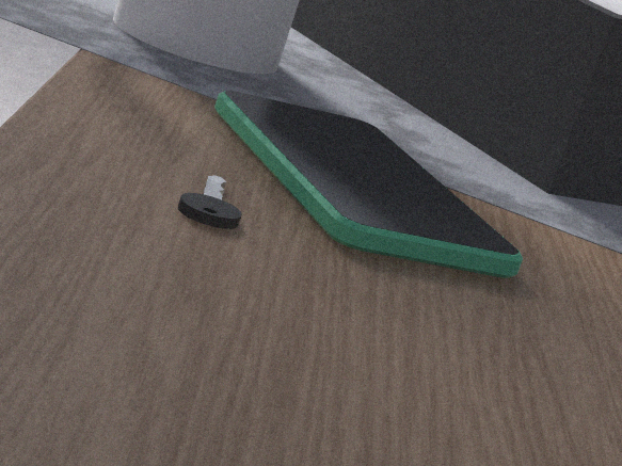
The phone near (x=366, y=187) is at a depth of 55.6cm.
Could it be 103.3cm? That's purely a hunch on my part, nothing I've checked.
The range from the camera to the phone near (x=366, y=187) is 55.6cm.
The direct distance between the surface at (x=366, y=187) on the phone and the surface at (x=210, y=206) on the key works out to 7.7cm.
